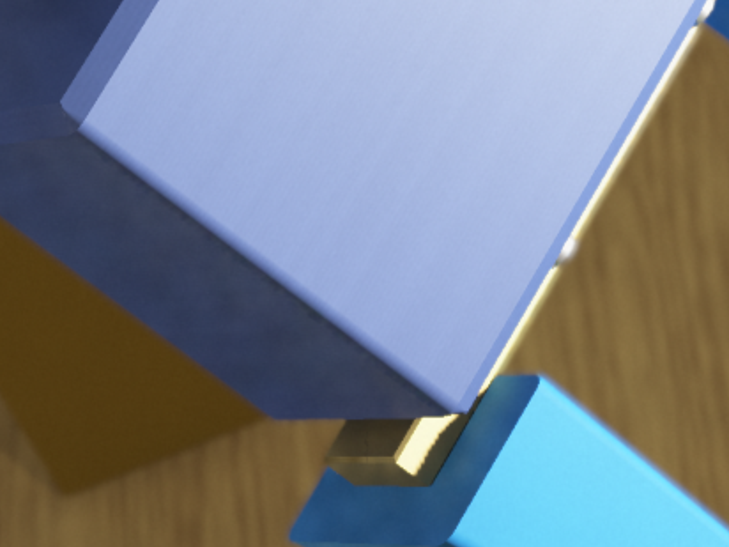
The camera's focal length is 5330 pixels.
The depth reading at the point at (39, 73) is 592 millimetres.
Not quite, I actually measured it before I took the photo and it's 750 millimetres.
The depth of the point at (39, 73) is 750 millimetres.
